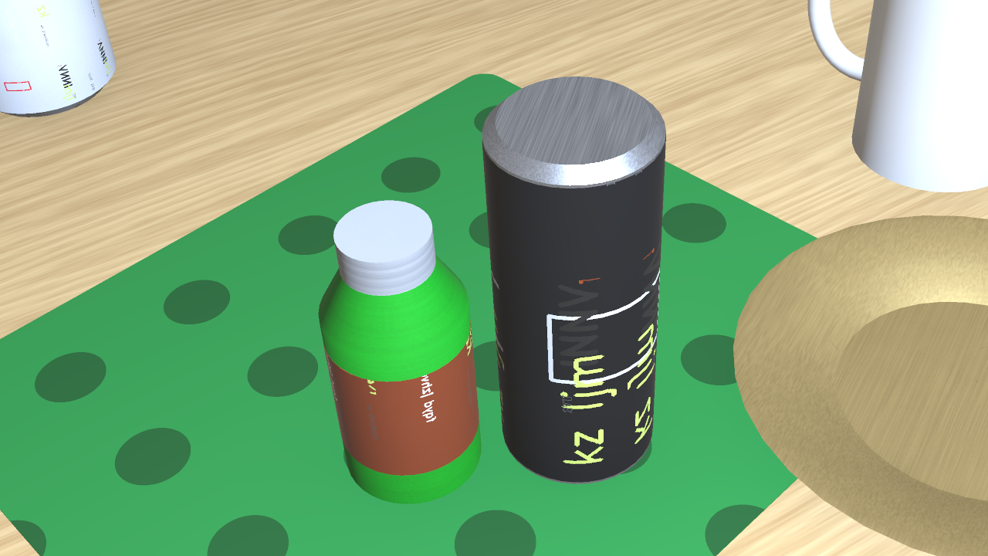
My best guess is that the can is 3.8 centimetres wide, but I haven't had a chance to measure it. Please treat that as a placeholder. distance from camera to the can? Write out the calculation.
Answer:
Physical size ≈ 5.1 cm
Opposite edges: (492, 280), (659, 280)
Size in pixels = 659 - 492 = 167 px
Focal length ≈ 1260 px
Distance from the camera = focal length · physical size / size in pixels = 1260 · 5.1 / 167 = 38.5 cm
